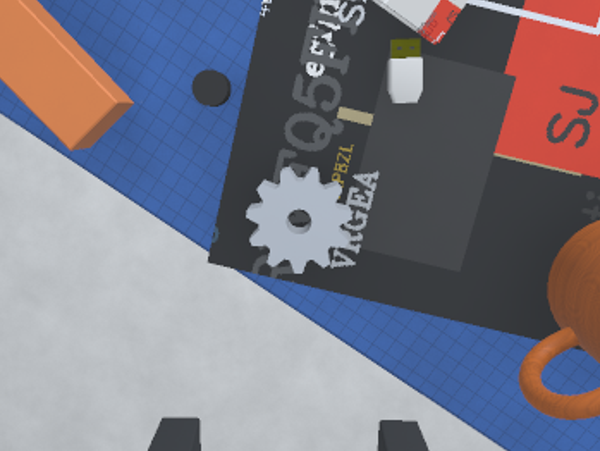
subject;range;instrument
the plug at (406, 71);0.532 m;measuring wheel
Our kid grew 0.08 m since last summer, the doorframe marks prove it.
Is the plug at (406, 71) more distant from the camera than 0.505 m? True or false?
True

